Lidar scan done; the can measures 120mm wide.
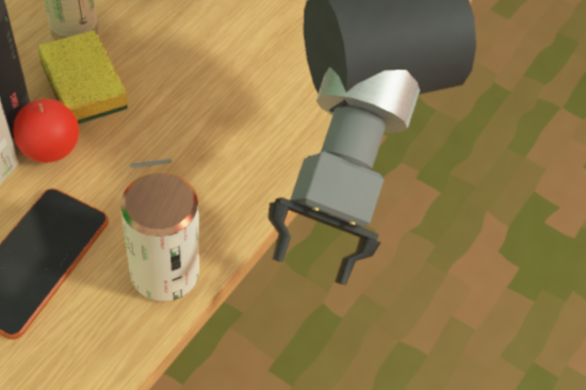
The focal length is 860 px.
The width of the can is 120mm.
